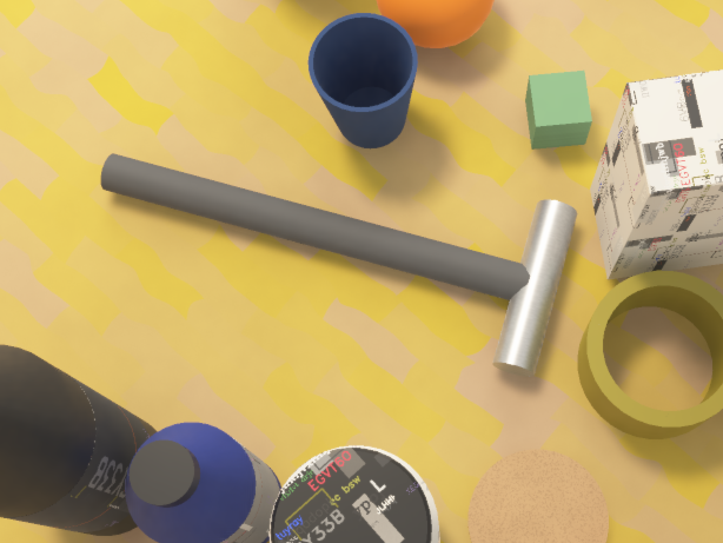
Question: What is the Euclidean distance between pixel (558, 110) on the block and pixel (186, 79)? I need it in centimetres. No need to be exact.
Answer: 25 cm

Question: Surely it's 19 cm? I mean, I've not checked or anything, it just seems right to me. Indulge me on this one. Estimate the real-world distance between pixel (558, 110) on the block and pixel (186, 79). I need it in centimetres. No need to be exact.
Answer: 25 cm

